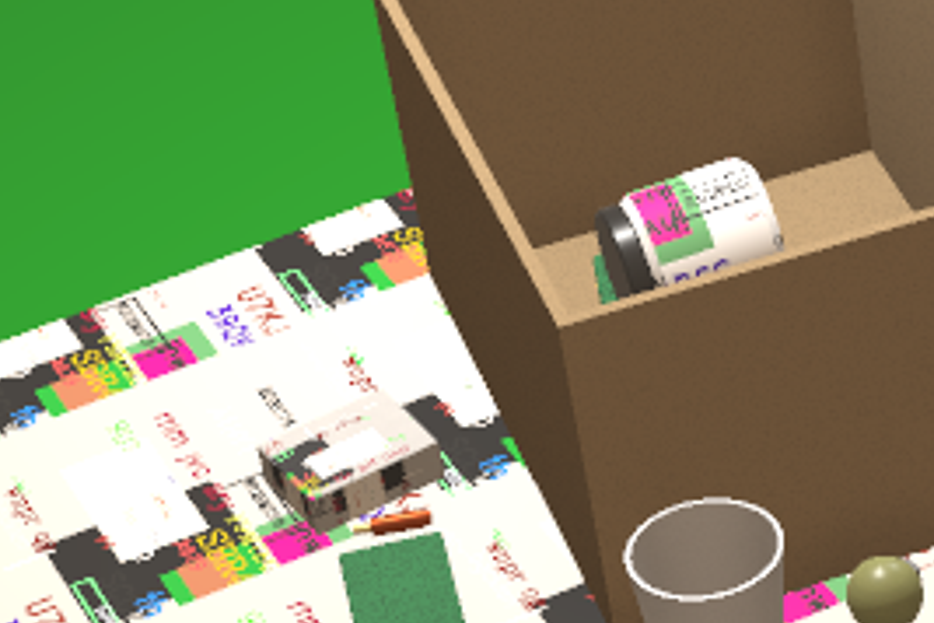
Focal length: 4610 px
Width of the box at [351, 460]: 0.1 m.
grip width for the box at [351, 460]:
0.1 m
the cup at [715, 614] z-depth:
2.7 m
